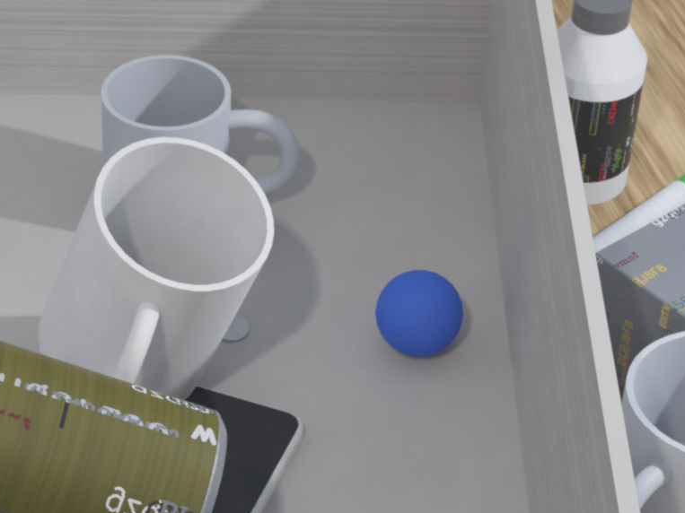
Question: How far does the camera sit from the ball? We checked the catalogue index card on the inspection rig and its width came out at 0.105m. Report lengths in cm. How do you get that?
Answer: Physical size: about 4.2 cm
Endpoints: (375, 313), (462, 313)
Size in pixels = 462 - 375 = 87 px
Focal length: about 2190 px
Distance from the camera = focal length * physical size / size in pixels = 2190 * 4.2 / 87 = 105.7 cm
